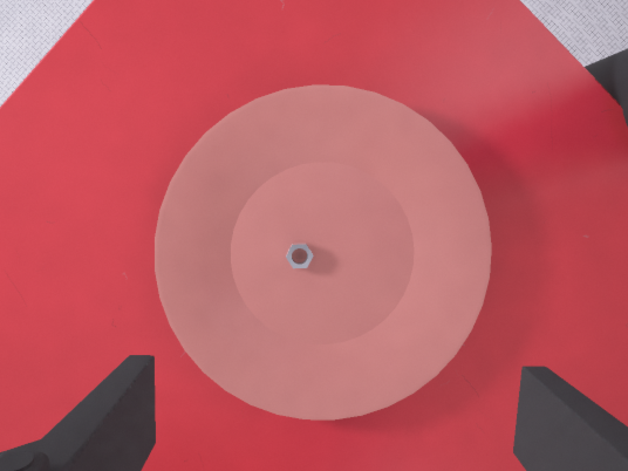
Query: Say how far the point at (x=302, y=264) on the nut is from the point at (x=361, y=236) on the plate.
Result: It comes to 4.5 cm.
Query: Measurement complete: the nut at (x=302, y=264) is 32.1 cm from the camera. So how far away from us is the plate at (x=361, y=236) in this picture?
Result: 33 cm from the camera.
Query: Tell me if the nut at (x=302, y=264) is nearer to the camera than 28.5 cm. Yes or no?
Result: No
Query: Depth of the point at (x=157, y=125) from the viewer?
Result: 31.9 cm.
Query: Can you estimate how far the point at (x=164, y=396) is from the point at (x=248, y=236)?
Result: It comes to 12.9 cm.
